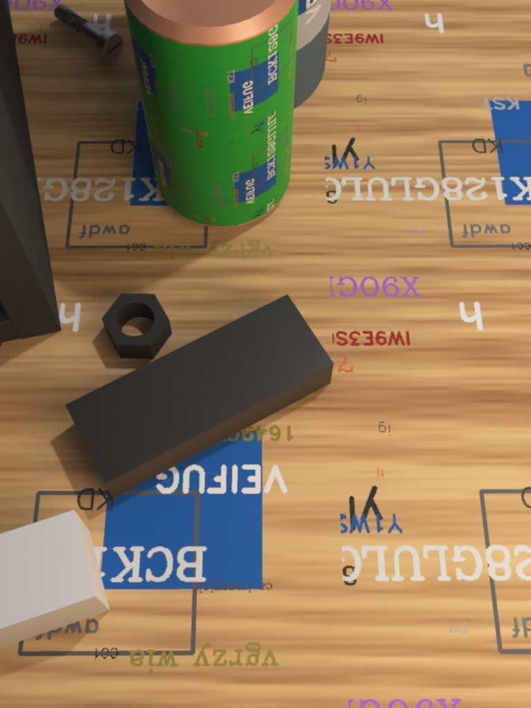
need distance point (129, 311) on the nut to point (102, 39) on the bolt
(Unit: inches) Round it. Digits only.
6
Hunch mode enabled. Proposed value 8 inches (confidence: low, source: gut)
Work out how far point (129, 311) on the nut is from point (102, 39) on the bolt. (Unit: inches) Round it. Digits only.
6
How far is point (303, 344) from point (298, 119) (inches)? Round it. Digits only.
6
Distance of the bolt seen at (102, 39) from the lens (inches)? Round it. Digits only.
17
